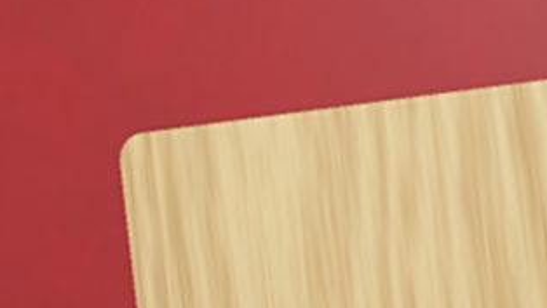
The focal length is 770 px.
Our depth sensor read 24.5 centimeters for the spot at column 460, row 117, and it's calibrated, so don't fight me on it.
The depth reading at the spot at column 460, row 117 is 24.5 centimeters.
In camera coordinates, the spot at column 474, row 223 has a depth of 24.3 centimeters.
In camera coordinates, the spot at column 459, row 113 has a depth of 24.5 centimeters.
